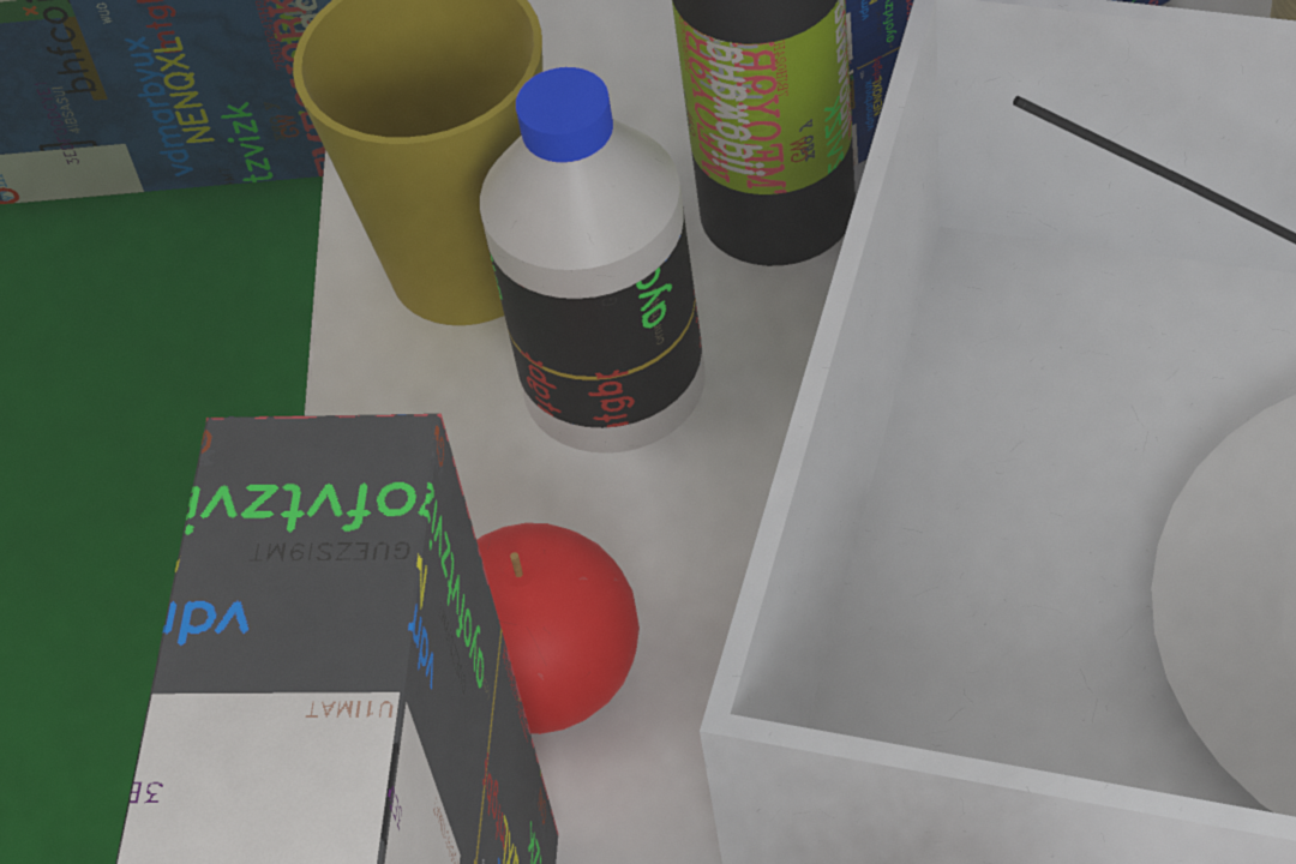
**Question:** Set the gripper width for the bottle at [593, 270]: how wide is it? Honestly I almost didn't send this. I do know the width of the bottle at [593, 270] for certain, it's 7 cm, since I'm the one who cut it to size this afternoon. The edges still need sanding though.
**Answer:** 7 cm.

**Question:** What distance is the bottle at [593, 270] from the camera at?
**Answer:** 86 cm.

